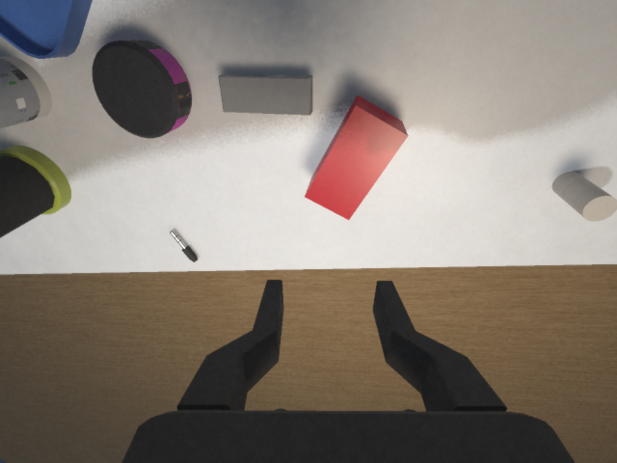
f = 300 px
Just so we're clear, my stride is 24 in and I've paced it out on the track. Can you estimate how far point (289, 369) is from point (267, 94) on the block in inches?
About 66.8 in
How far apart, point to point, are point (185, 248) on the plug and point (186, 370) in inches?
About 70.8 in
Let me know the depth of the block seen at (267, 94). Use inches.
About 11.1 in
